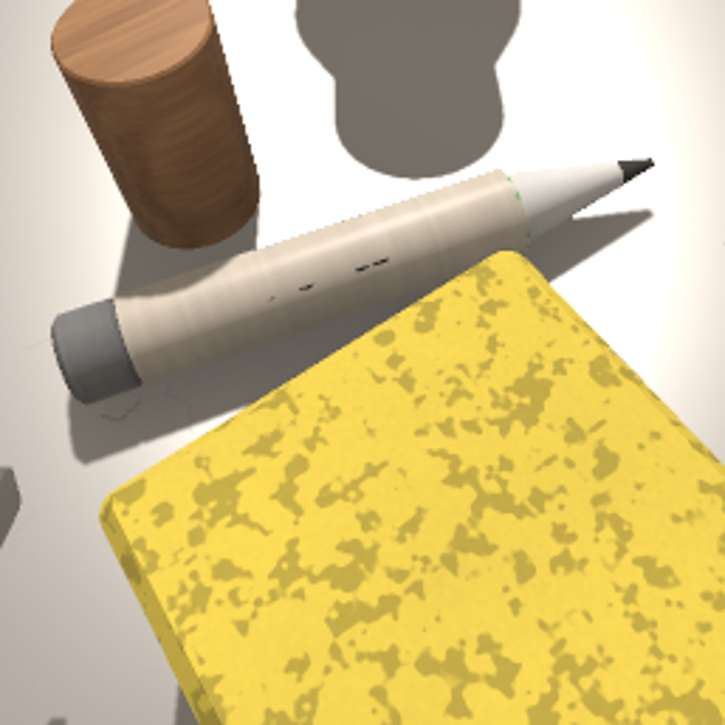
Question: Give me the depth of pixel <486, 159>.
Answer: Approximately 16.3 cm

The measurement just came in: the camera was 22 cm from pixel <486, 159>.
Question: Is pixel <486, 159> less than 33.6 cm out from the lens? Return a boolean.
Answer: True

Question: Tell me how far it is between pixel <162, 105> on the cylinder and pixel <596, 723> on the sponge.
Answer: Approximately 13 cm

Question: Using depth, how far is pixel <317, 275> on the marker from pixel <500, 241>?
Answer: Approximately 4.1 cm

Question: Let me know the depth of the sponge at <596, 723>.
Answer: Approximately 11.1 cm

